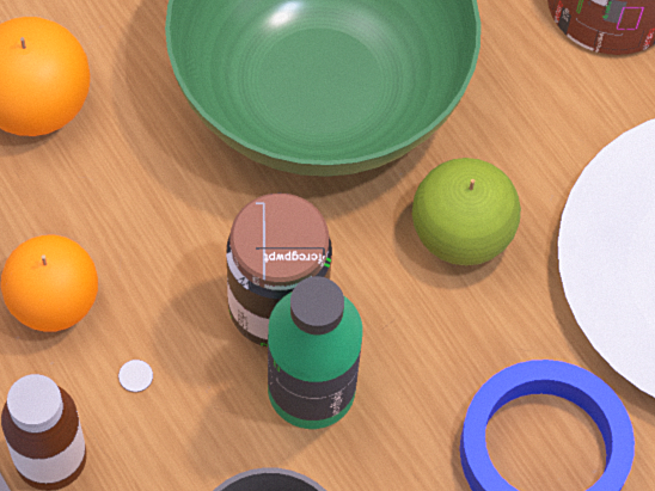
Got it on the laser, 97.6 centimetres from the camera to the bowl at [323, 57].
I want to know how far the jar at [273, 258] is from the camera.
84.5 centimetres.
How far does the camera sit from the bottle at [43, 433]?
82.3 centimetres.
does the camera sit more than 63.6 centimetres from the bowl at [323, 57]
yes
